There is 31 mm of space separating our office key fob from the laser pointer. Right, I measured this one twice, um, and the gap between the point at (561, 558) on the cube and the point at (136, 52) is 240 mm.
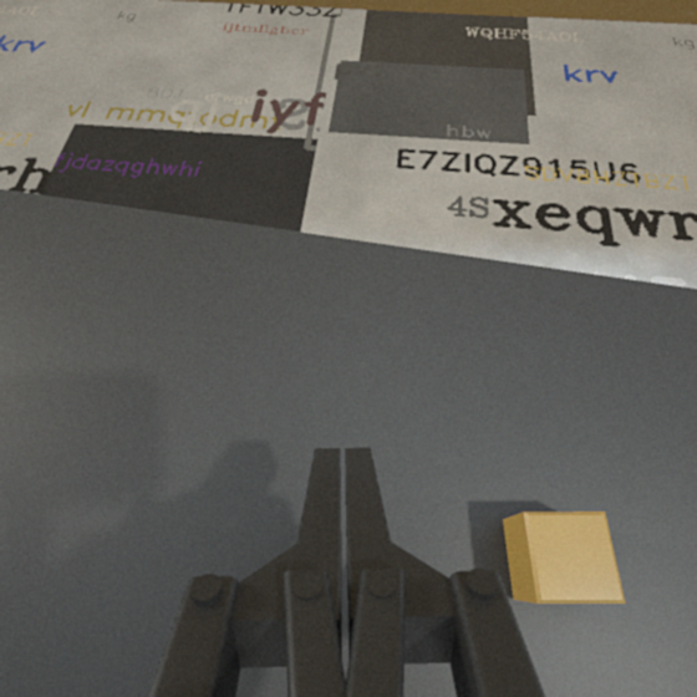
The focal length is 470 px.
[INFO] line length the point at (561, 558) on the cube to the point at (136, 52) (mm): 240
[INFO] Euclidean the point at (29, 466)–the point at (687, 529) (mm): 169
